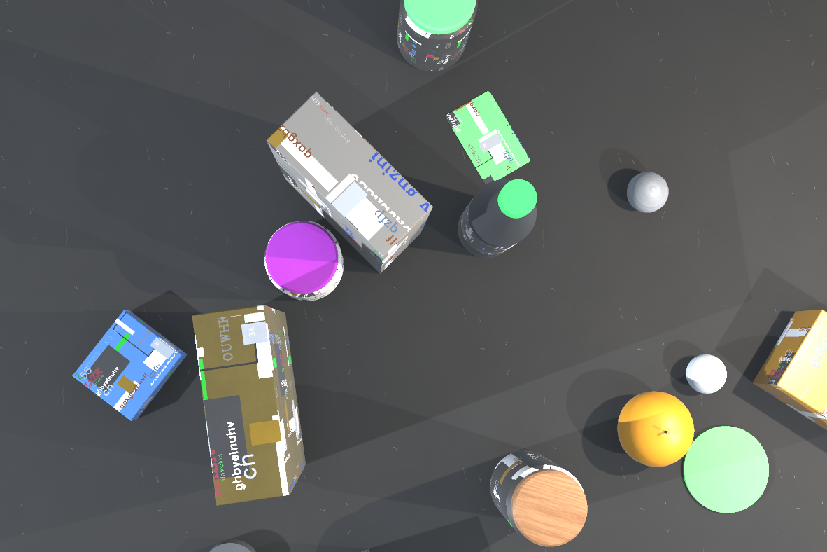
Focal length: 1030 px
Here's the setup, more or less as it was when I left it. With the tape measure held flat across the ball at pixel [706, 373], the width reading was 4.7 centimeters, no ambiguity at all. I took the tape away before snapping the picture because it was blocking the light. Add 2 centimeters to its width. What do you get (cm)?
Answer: 6.7 centimeters
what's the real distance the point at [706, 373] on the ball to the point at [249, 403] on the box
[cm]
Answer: 56.1 centimeters
